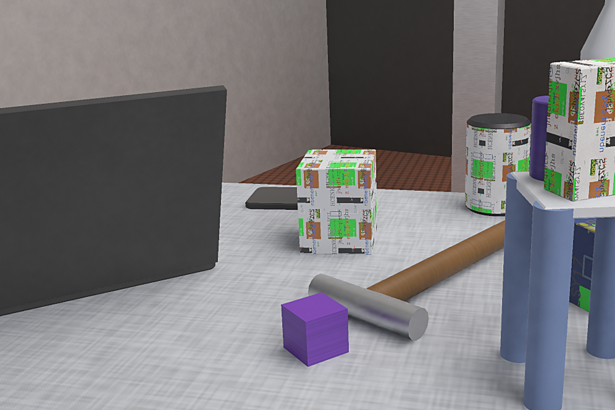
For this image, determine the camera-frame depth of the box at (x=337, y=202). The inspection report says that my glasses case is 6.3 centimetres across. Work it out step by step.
True span ≈ 8.0 cm
Opposite edges: (297, 202), (376, 202)
Apparent span = 376 − 297 = 79 px
Focal length ≈ 740 px
Depth = focal length × true span / apparent span = 740 × 8.0 / 79 = 74.9 cm
